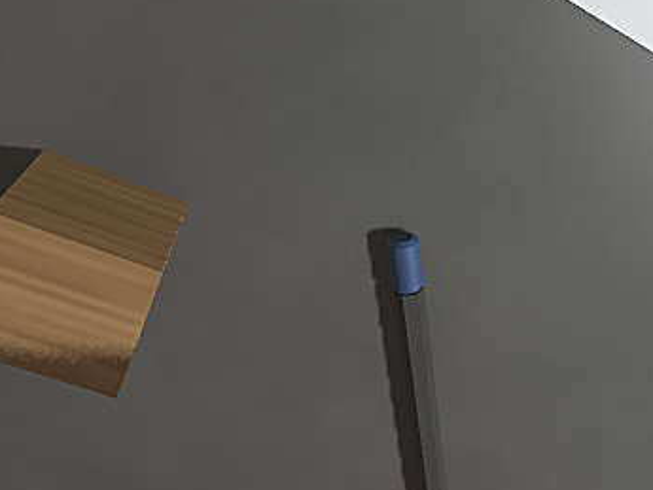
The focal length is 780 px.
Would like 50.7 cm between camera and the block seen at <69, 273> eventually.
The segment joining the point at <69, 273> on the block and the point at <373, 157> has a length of 6.8 cm.
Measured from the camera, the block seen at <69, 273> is 14.8 cm away.
